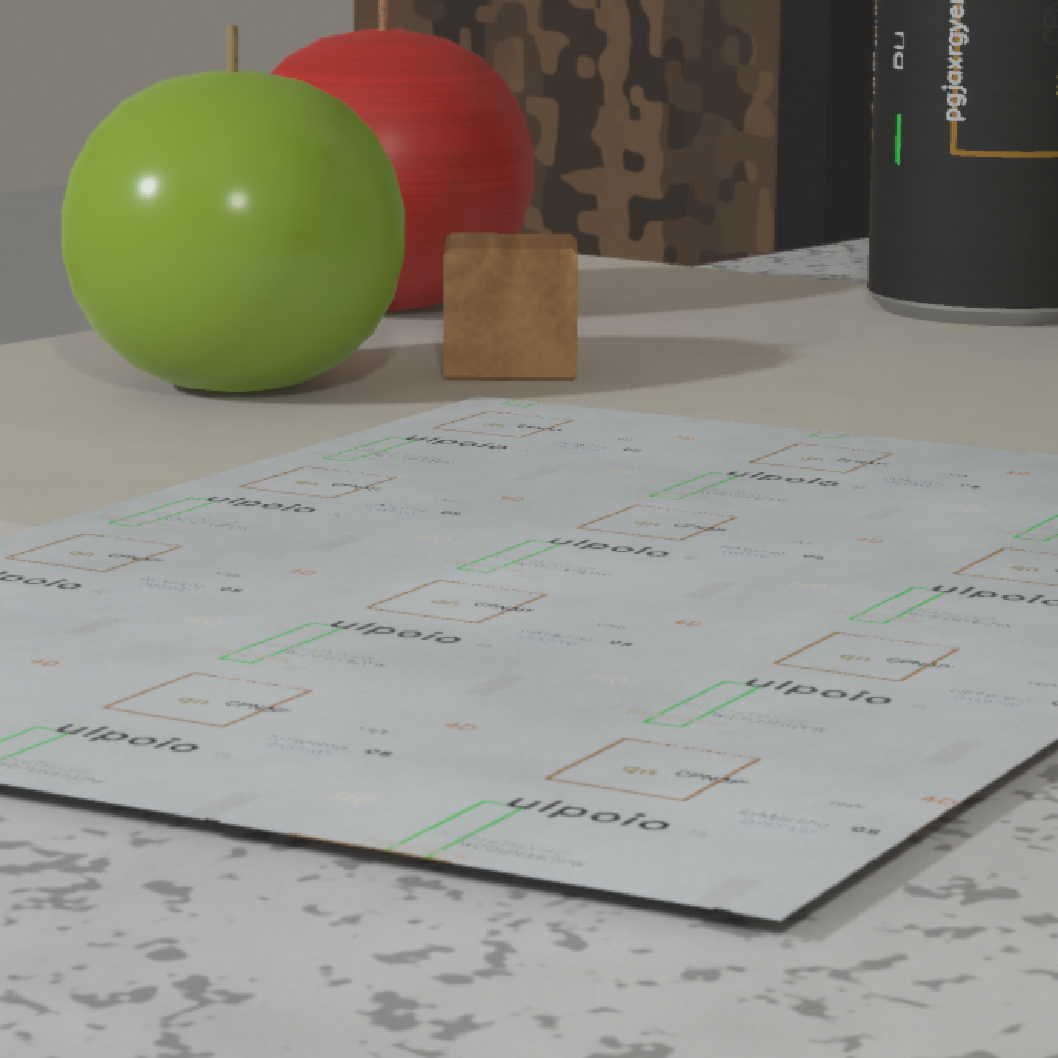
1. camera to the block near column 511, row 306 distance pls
About 77.8 cm.
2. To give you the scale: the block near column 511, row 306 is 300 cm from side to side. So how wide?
I think there's been a mix-up: it looks like 3 cm, not 300 cm.
